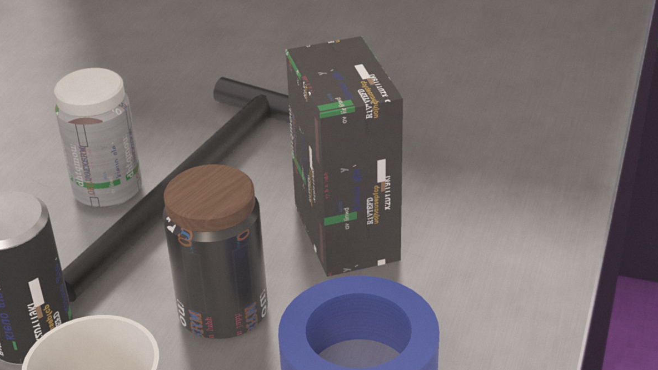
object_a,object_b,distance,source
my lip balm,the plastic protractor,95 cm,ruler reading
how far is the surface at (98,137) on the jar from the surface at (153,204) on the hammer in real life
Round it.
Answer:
7 cm
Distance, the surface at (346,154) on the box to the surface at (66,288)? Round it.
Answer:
25 cm
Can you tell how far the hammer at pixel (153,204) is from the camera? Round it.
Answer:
96 cm
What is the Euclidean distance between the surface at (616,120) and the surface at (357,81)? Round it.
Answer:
35 cm
